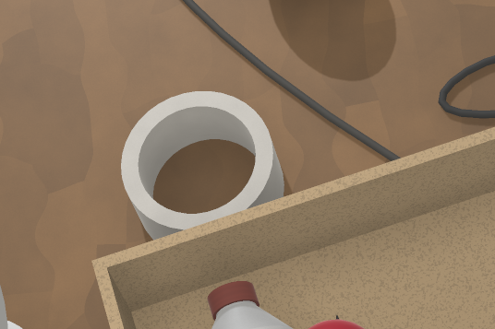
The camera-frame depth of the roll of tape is 1.47 m.
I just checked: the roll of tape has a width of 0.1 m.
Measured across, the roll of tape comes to 0.1 m.
